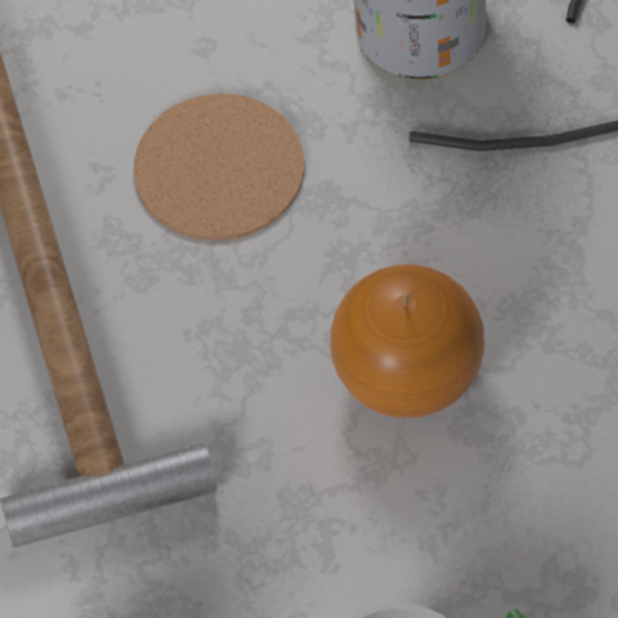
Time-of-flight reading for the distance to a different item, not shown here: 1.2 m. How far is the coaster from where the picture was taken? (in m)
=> 2.17
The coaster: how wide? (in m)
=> 0.09
